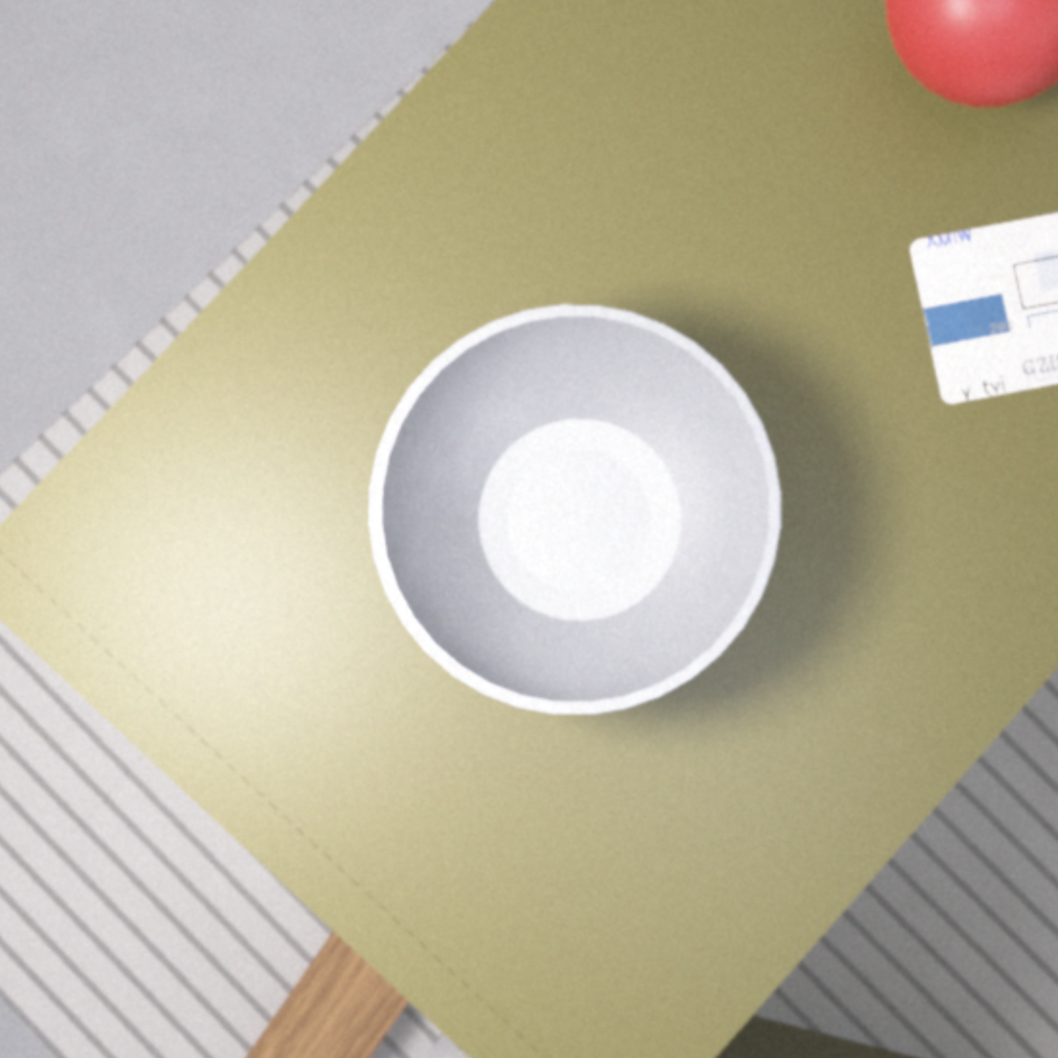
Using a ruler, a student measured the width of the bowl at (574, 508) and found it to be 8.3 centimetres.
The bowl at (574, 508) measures 8.3 centimetres across.
